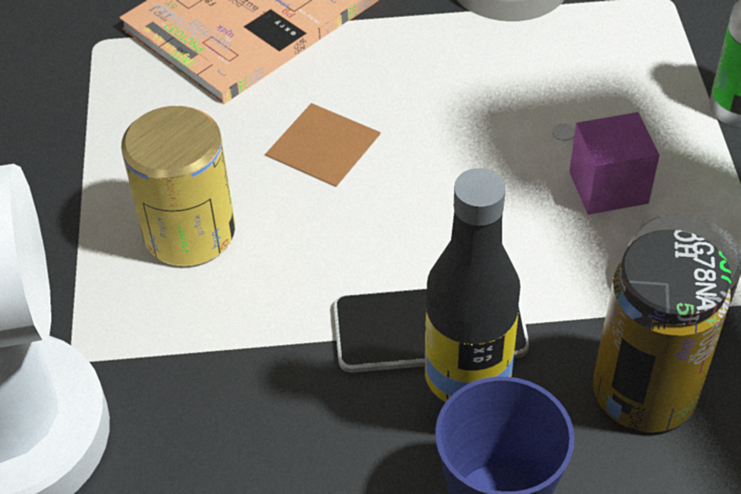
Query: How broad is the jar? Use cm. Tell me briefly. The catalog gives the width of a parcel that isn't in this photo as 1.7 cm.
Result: 7 cm, roughly.
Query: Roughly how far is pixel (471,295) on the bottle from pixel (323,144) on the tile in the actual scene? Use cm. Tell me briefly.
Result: Roughly 34 cm.
